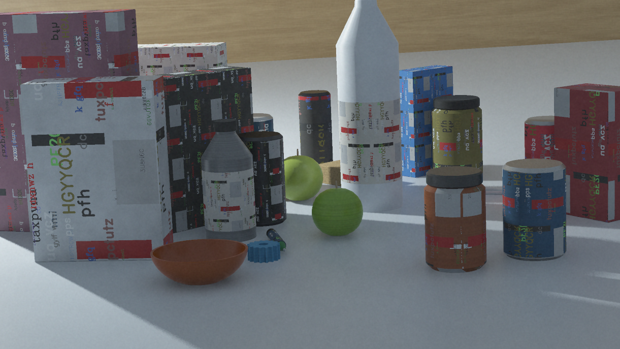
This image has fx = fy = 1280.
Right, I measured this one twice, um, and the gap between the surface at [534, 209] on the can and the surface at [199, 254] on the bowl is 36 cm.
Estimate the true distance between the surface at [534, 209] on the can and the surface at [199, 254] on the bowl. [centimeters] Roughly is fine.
36 cm
